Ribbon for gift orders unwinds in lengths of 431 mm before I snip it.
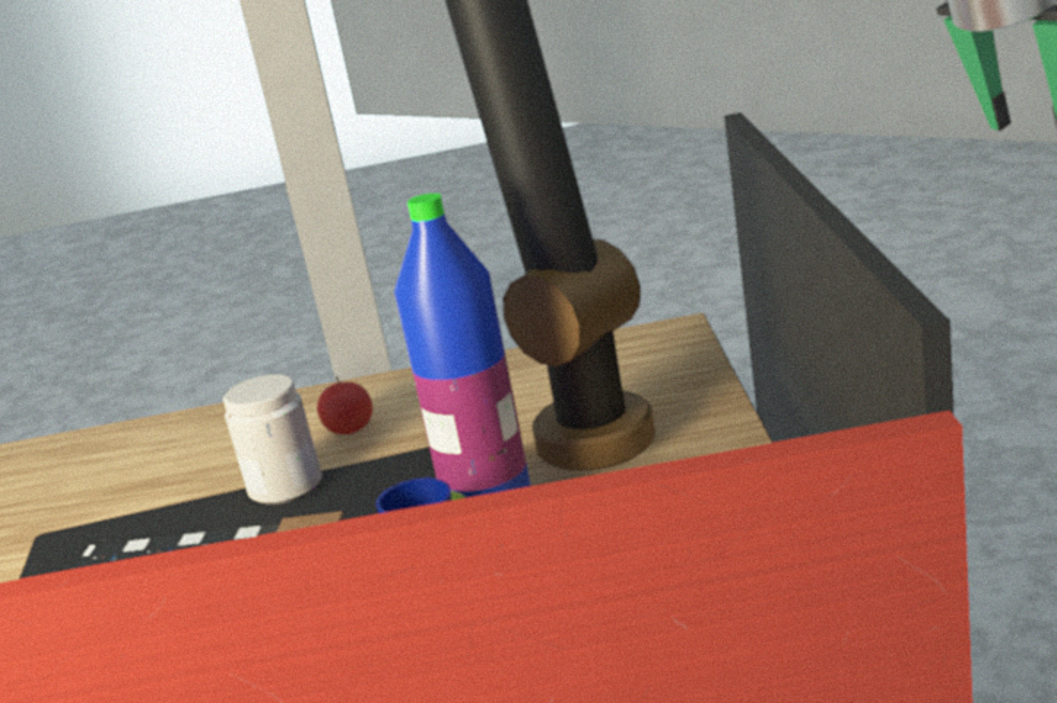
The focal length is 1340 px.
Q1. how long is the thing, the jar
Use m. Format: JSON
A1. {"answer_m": 0.134}

